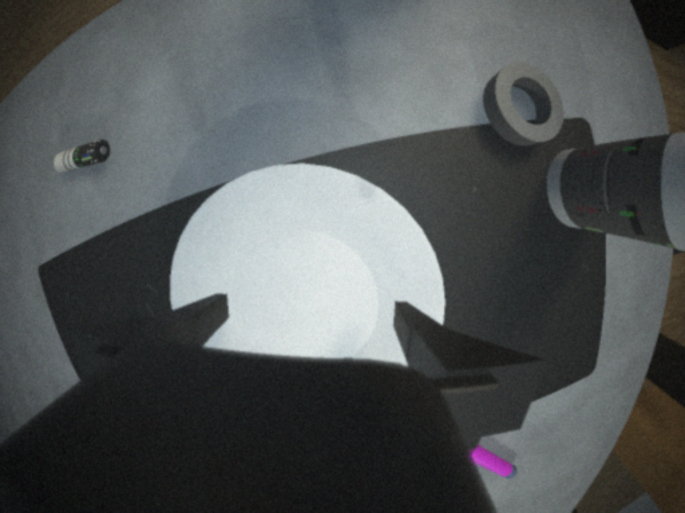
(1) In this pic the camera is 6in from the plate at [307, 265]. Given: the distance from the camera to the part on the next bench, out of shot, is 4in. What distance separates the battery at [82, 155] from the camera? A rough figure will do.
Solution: 5in
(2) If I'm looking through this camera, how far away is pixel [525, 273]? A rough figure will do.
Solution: 6in
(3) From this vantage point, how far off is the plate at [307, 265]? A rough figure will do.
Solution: 6in
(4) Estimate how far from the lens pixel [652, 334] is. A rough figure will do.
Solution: 6in
